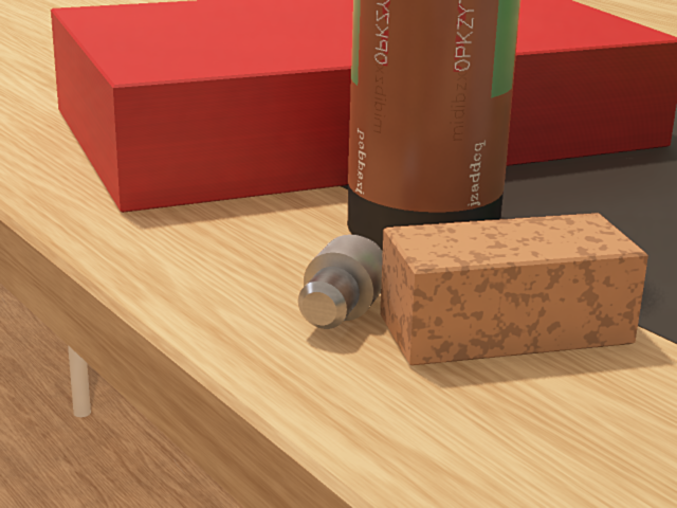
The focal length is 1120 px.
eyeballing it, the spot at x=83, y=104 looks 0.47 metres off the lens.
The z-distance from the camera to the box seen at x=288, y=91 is 0.38 metres.
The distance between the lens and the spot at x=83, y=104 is 0.41 metres.
